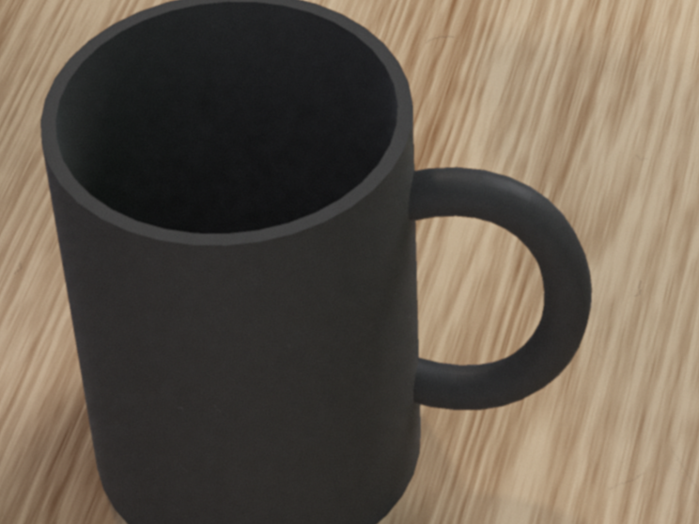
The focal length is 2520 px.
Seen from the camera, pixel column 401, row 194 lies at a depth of 49.3 centimeters.
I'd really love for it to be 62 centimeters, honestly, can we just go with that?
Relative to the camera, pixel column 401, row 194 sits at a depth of 49.3 centimeters.
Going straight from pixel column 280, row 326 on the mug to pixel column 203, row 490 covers 5.3 centimeters.
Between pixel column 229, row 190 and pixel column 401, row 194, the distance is 7.4 centimeters.
